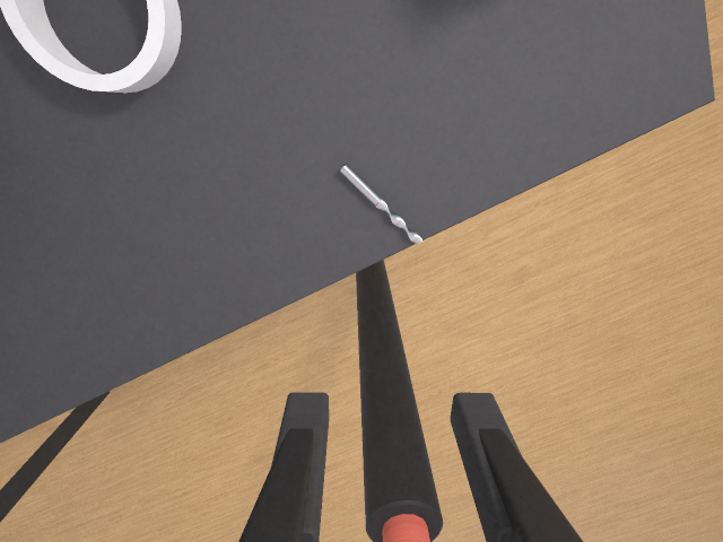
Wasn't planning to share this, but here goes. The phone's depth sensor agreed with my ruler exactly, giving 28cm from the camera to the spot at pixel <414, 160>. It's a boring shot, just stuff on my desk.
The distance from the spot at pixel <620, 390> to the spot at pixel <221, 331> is 179cm.
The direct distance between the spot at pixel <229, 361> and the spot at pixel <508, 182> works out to 138cm.
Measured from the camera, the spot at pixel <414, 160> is 28cm away.
